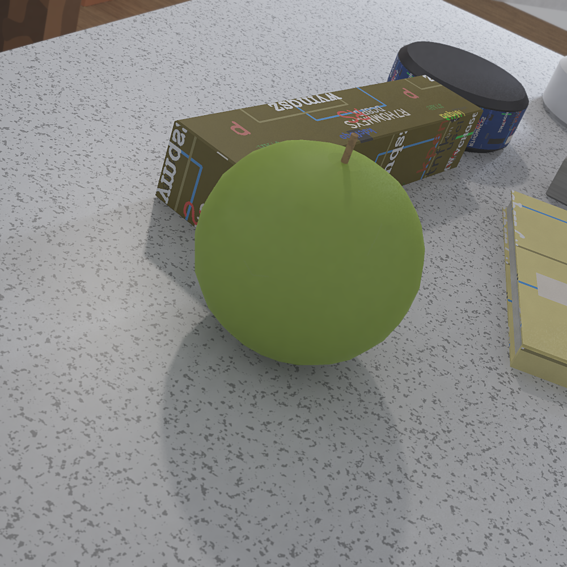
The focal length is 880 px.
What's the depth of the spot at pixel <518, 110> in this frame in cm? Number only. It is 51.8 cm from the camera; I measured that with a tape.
51.8
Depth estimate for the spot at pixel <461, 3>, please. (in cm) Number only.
451.1
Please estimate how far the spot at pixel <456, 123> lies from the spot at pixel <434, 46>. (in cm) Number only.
11.2
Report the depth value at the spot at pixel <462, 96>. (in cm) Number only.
50.2
